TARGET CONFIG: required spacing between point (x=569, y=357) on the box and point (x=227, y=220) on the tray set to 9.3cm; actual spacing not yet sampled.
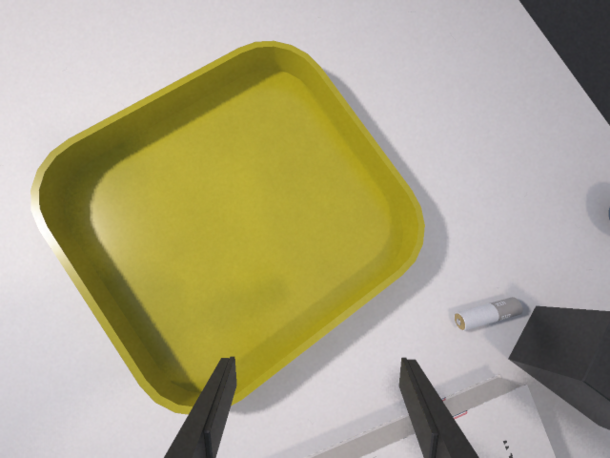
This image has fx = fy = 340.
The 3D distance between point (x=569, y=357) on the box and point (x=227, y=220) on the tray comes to 25.2cm.
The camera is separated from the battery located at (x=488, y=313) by 25.7cm.
